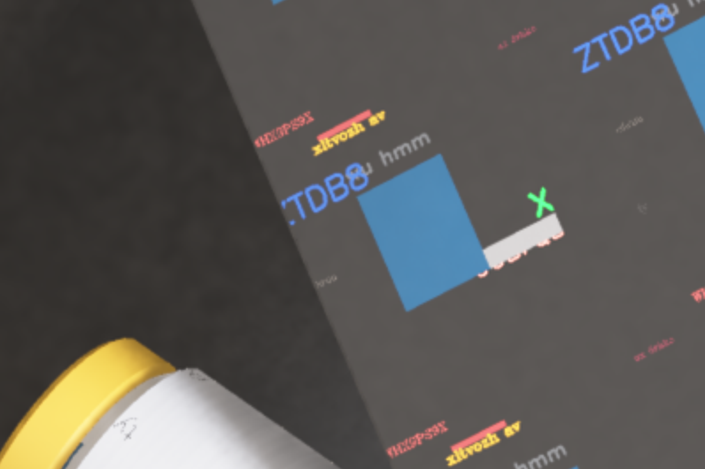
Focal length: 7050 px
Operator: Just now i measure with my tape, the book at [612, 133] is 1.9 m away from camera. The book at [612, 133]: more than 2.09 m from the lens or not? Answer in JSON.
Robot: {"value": false}
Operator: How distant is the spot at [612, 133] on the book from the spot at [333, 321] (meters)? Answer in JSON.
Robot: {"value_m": 0.09}
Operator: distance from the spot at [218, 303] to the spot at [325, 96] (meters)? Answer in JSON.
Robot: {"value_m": 0.16}
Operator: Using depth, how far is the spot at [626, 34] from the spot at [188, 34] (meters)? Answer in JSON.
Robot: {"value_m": 0.23}
